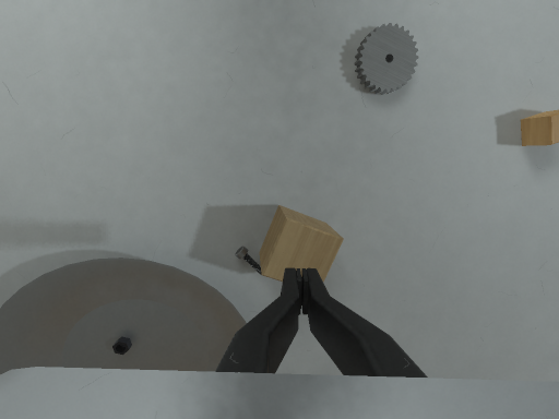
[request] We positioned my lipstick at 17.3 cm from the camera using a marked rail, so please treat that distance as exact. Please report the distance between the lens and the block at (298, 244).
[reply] ~18.9 cm
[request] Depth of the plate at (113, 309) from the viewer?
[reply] ~23 cm
